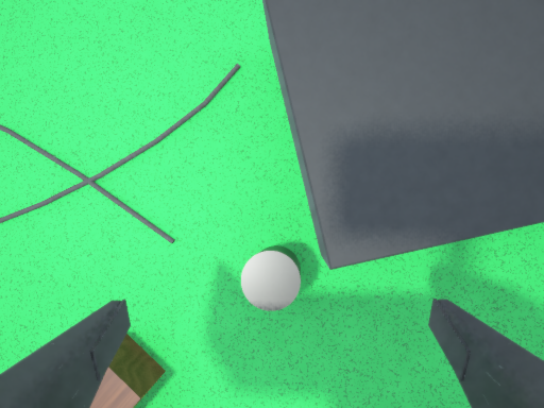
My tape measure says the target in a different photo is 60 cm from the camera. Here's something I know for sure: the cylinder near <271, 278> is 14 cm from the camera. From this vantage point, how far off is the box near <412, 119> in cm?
That's 11 cm.

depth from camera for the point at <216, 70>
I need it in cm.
The camera is 18 cm from the point at <216, 70>.

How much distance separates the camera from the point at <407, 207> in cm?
The camera is 11 cm from the point at <407, 207>.

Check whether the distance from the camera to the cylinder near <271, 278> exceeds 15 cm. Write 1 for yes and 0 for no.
0

